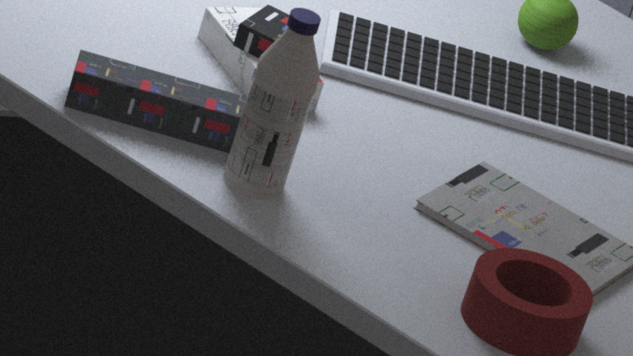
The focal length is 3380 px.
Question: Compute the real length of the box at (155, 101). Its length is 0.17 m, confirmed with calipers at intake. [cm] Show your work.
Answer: Actual size = 17.0 cm (as stated)
Answer: 17.0 cm
